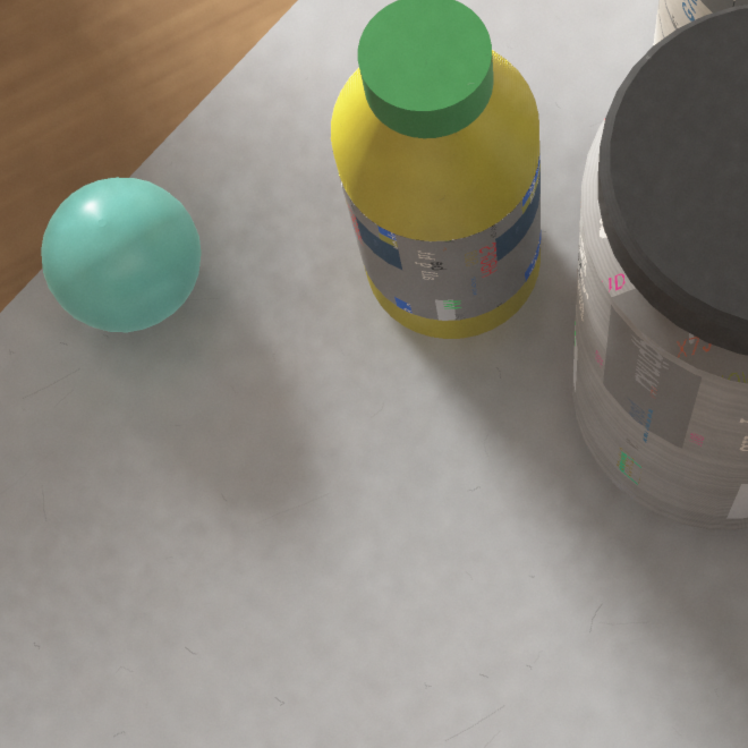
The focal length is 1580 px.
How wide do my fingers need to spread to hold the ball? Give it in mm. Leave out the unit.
41

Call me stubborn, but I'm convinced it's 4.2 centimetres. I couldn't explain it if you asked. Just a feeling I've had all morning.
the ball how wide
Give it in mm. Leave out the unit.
41

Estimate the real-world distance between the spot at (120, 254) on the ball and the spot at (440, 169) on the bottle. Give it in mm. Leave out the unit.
102

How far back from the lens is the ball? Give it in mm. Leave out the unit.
415

